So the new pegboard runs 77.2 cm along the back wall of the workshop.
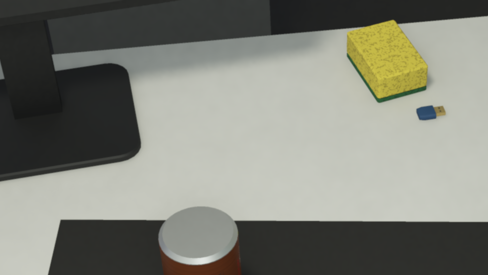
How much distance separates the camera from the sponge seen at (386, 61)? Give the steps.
Physical span: about 7.1 cm
Endpoints: (361, 77), (411, 44)
Span in pixels = sqrt((411 - 361)^2 + (77 - 44)^2) = 60 px
Focal length: about 1210 px
Distance from the camera = focal length * physical span / span in pixels = 1210 * 7.1 / 60 = 143.2 cm
